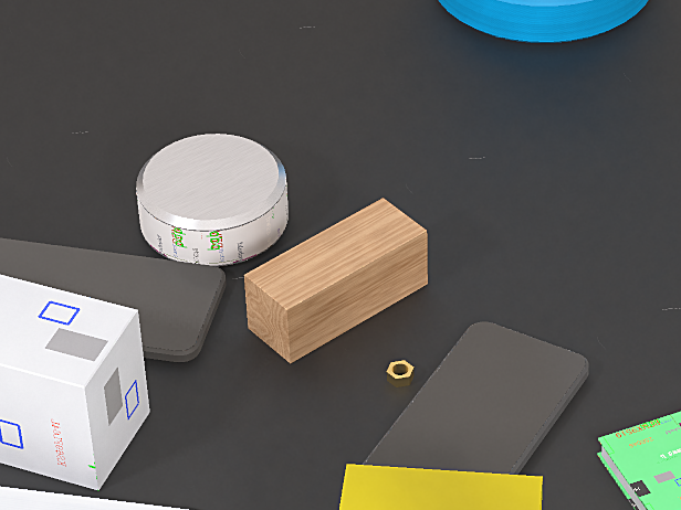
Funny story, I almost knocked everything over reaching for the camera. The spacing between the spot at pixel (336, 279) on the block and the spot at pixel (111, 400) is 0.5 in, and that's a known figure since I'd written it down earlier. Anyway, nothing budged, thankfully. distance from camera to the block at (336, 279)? ~4.4 feet
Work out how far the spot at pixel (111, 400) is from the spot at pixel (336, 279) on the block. That 0.5 in doesn't fit this picture. I'd estimate 0.5 feet.
